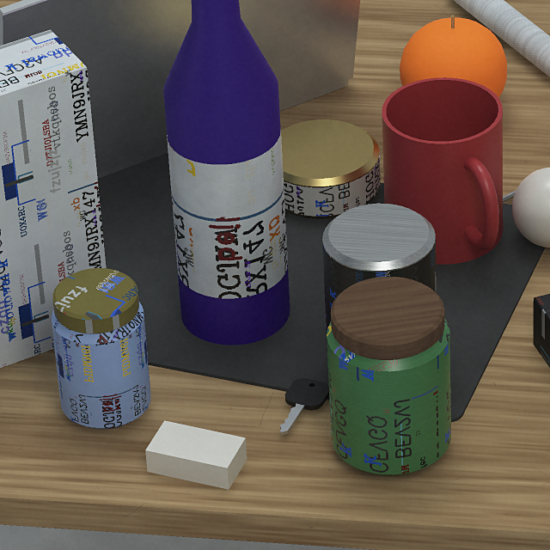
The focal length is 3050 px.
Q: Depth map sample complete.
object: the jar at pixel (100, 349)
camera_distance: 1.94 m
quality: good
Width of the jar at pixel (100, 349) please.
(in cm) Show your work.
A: Distance = 194.0 cm (from the question)
Edge pixels: (55, 352), (146, 344)
Apparent span = sqrt((146 - 55)**2 + (352 - 344)**2) = 91 px
True span = distance * apparent span / focal length = 194.0 * 91 / 3050 = 5.8 cm
